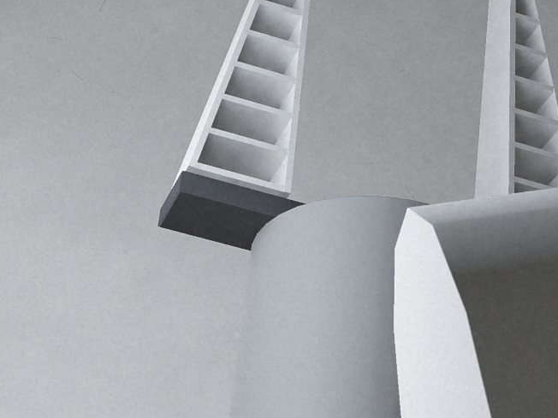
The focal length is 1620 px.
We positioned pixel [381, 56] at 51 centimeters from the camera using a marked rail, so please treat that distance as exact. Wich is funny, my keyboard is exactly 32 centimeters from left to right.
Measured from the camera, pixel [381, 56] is 51 centimeters away.
